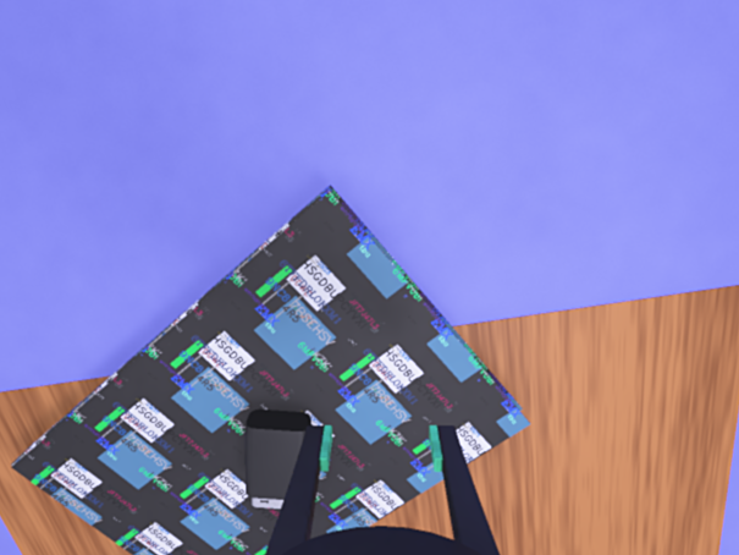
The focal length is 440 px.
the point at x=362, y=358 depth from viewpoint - 18.6 cm
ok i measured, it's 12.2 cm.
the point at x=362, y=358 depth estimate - 12.2 cm
